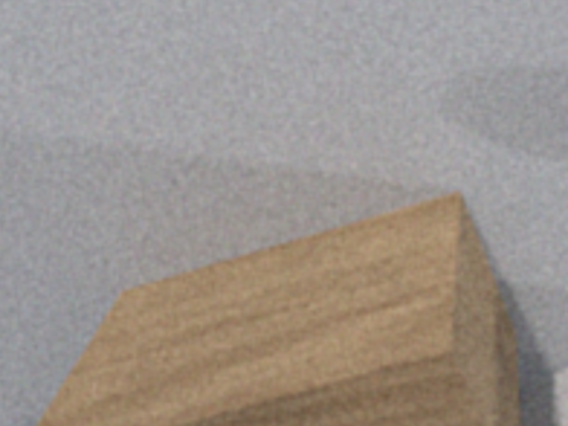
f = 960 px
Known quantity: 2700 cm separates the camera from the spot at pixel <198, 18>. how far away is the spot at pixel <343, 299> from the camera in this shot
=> 18.1 cm.
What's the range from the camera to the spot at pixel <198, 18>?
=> That 2700 cm doesn't fit this picture. I'd estimate 19.5 cm.
